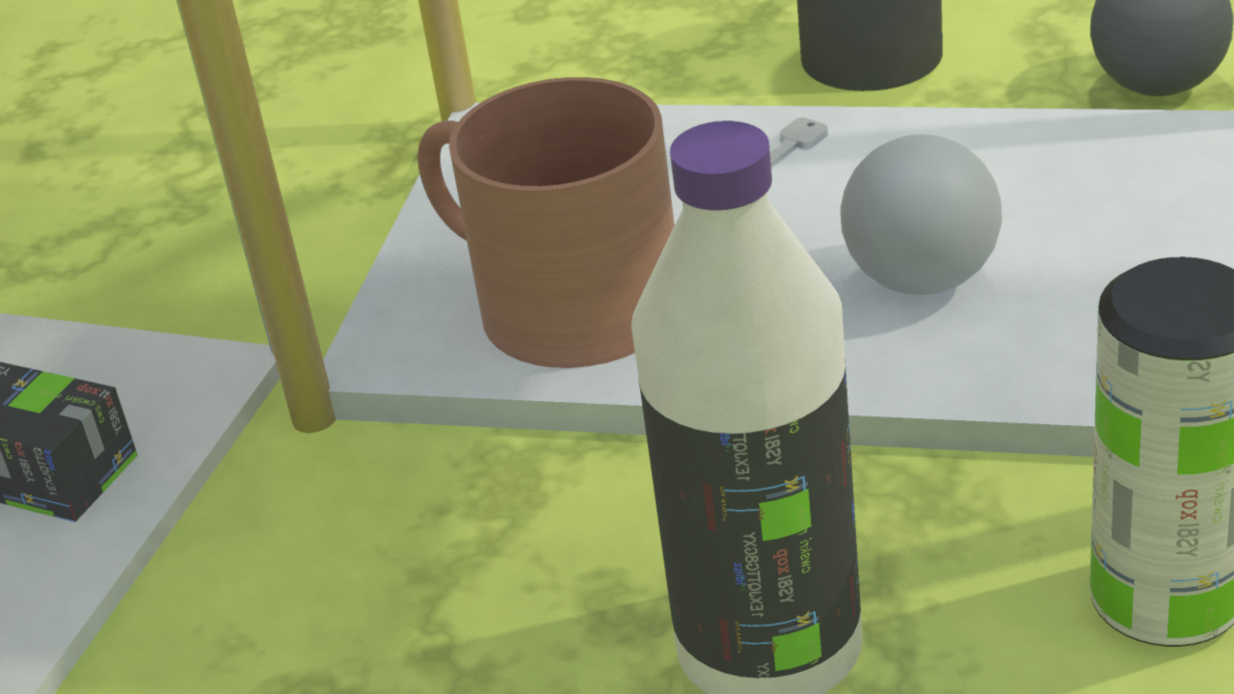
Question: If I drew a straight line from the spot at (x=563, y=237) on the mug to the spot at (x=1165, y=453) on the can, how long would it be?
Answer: 26.4 centimeters

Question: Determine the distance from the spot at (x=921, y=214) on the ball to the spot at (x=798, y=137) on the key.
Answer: 16 centimeters

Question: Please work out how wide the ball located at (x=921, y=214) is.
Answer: 6.5 centimeters

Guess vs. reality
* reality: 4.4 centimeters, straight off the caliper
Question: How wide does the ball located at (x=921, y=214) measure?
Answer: 4.4 centimeters

